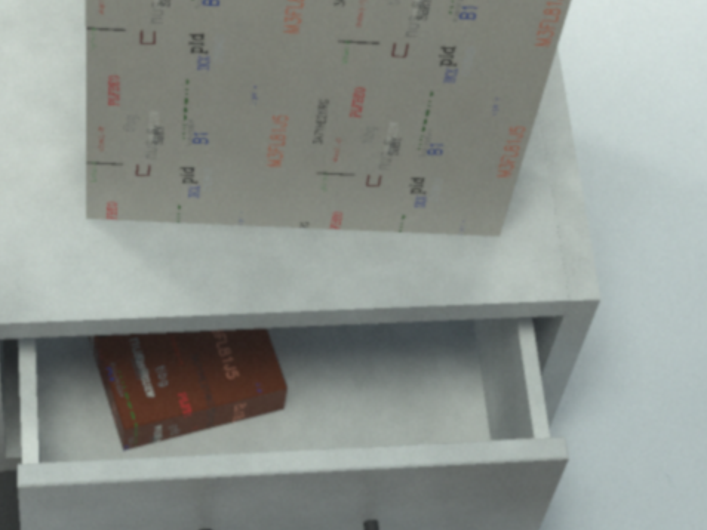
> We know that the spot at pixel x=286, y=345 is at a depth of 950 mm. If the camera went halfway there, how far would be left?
475 mm
